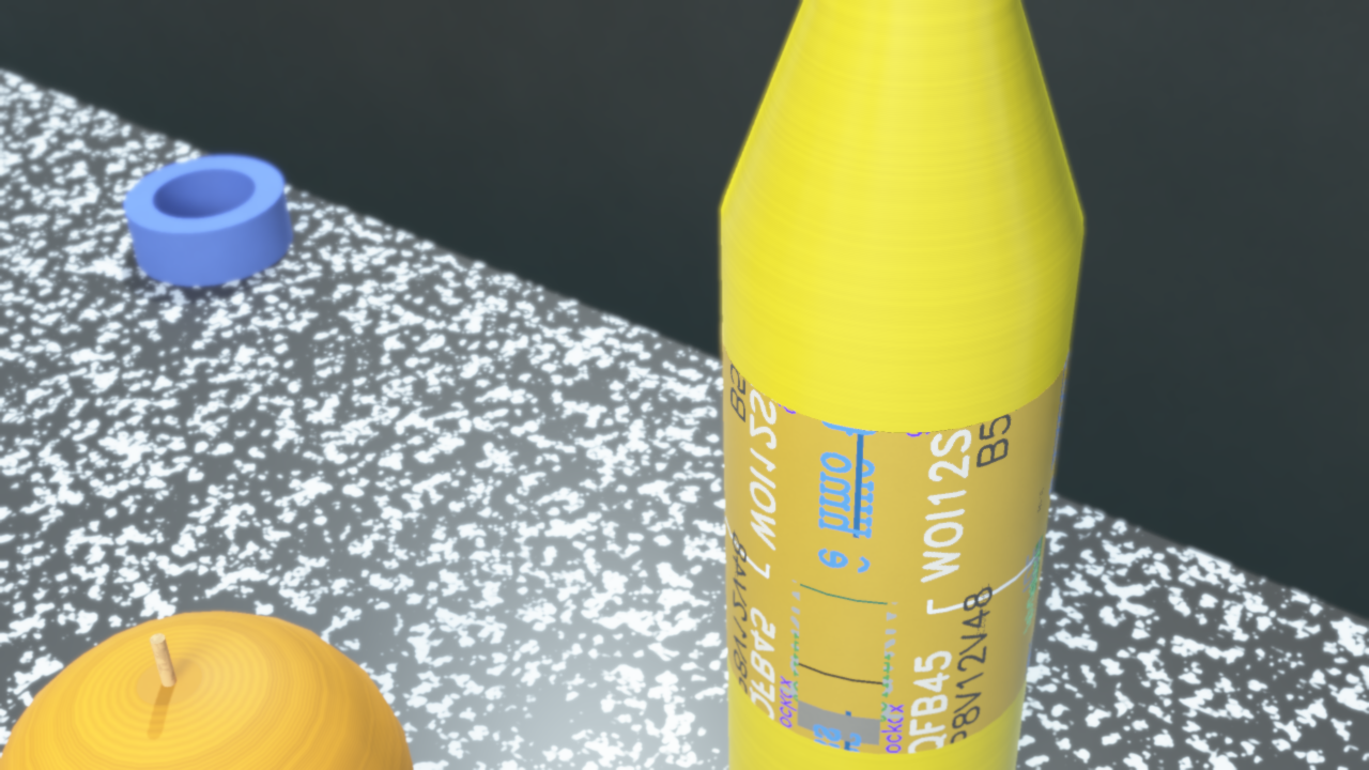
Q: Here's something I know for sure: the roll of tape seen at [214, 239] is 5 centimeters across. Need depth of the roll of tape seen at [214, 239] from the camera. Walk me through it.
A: Actual size = 5.0 cm, as given
Edges: (130, 236), (287, 205)
Apparent size = √((287 − 130)² + (236 − 205)²) = 160 px
Focal length ≈ 1720 px
Distance from the camera = focal length × actual size ÷ apparent size = 1720 × 5.0 ÷ 160 = 53.8 cm
